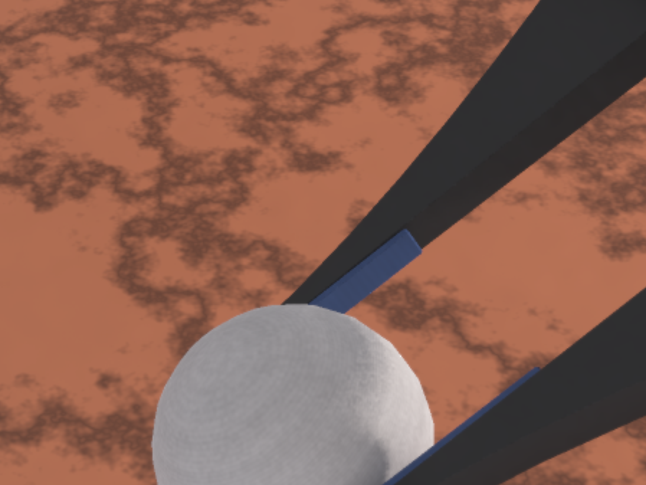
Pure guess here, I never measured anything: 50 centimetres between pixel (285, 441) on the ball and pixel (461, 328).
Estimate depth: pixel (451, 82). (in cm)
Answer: Roughly 81 centimetres.
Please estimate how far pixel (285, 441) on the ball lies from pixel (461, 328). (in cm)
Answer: Somewhere around 47 centimetres.
